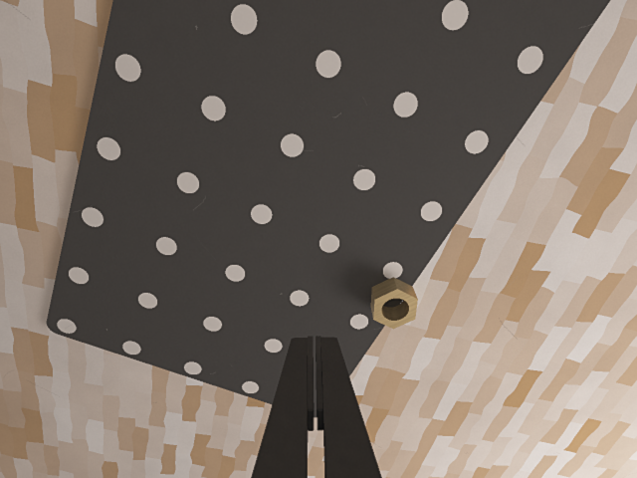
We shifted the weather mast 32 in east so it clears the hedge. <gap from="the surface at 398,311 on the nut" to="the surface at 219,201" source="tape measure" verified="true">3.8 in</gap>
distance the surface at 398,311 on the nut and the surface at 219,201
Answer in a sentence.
Between the surface at 398,311 on the nut and the surface at 219,201, the distance is 3.8 in.
